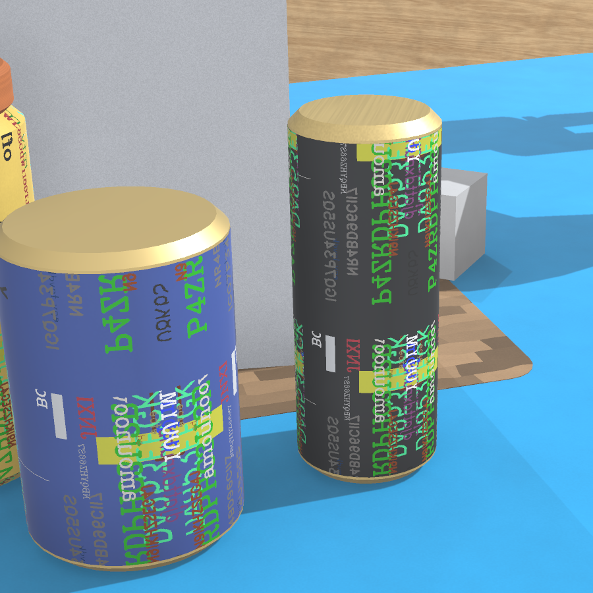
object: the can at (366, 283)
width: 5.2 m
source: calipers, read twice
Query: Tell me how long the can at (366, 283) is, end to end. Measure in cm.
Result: Approx. 13.9 centimetres
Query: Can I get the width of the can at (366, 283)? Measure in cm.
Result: That 5.2 m doesn't fit this picture. I'd estimate 5.2 centimetres.
